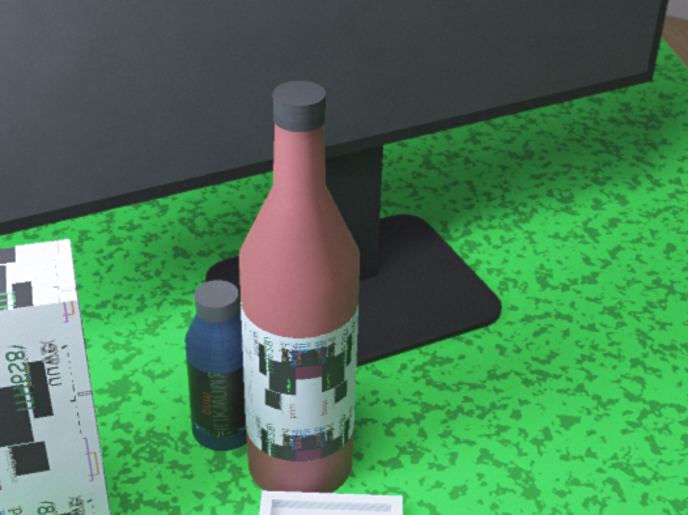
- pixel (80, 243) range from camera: 1031 mm
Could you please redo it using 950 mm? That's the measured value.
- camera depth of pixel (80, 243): 950 mm
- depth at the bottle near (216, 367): 718 mm
